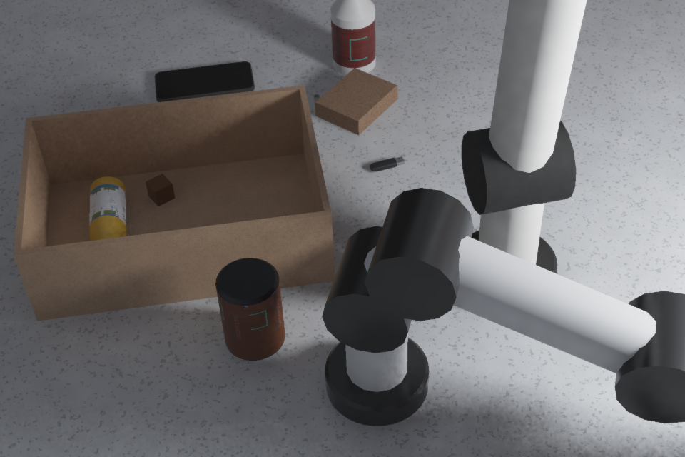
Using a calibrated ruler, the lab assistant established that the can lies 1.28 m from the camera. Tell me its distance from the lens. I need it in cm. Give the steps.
Distance = 128.0 cm (from the question)
There's nothing to calculate: the depth is 128.0 cm.
